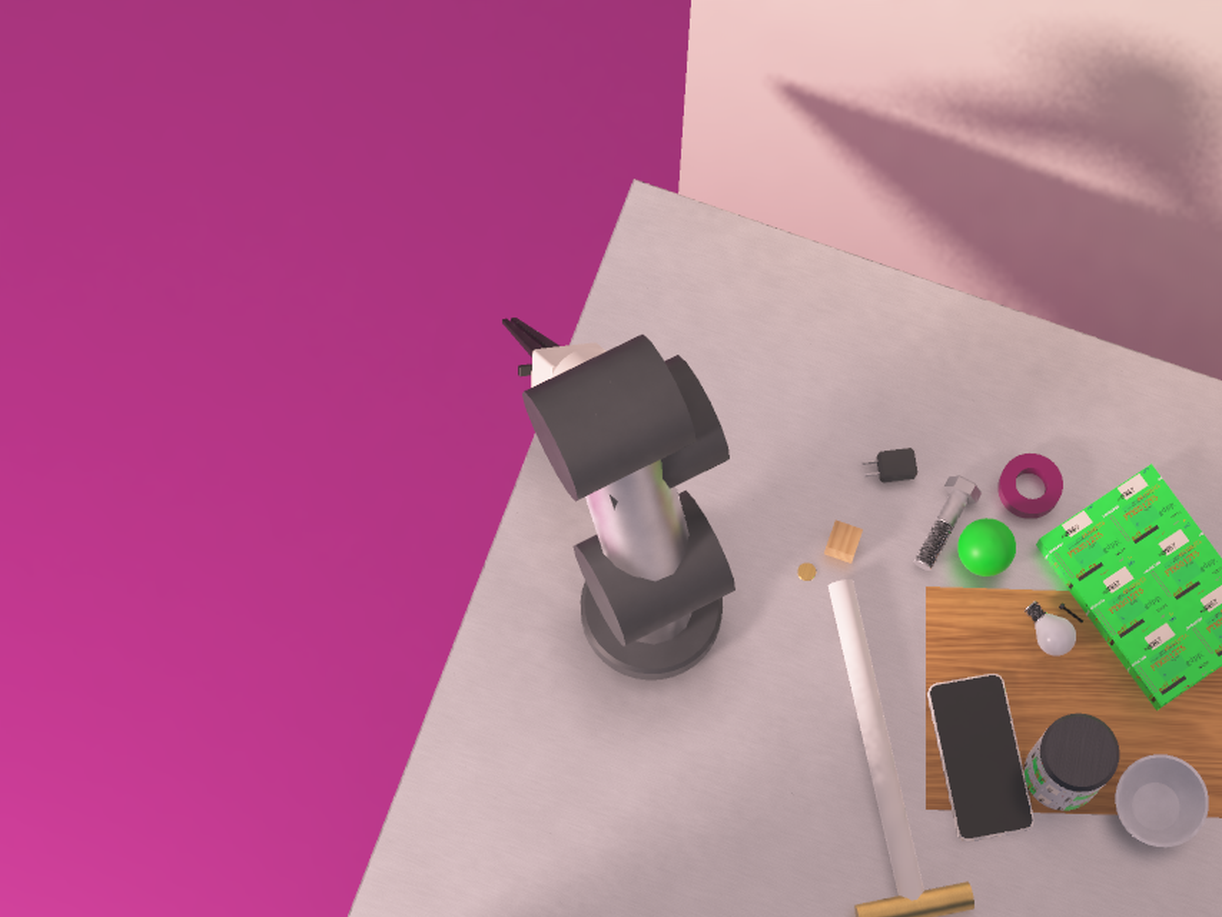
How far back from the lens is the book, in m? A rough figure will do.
2.7 metres.

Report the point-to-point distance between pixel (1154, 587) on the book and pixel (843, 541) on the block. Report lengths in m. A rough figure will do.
0.3 metres.

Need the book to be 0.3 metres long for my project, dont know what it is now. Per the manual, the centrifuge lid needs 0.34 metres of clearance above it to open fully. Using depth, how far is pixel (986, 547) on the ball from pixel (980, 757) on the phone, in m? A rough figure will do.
0.2 metres.

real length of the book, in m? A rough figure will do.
0.2 metres.

